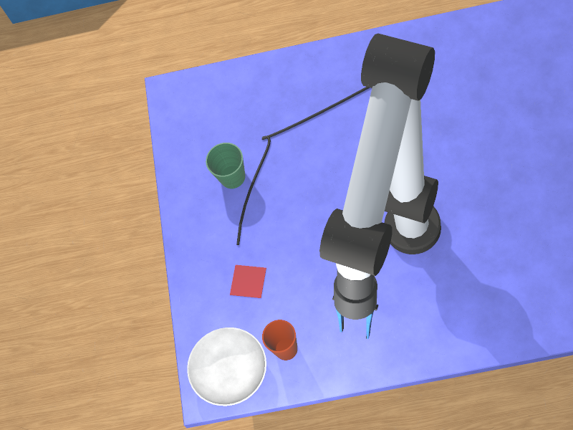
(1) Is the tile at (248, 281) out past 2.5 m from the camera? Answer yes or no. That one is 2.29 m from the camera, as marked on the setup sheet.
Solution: no
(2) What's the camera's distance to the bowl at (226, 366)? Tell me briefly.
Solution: The camera is 2.23 m from the bowl at (226, 366).
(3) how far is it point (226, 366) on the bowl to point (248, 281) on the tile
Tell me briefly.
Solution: 0.17 m
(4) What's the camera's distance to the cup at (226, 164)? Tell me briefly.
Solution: That's 2.39 m.
